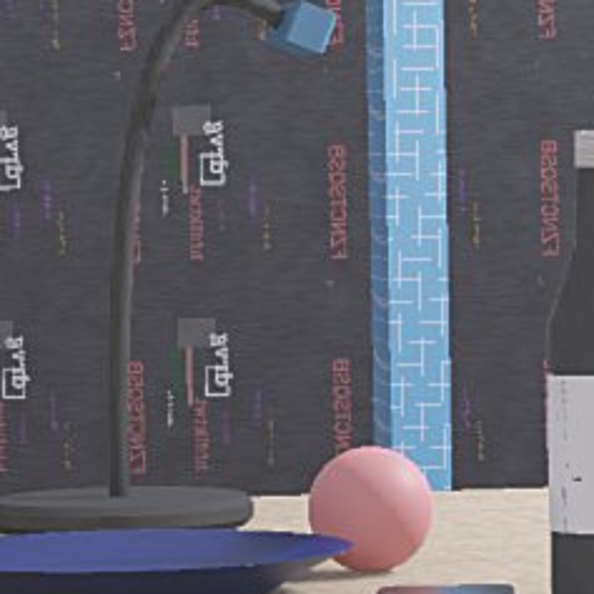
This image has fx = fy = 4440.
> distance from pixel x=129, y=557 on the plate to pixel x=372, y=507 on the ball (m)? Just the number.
0.13
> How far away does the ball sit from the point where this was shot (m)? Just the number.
2.33
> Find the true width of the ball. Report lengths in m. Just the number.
0.06
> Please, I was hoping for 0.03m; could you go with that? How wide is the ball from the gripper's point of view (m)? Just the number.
0.06
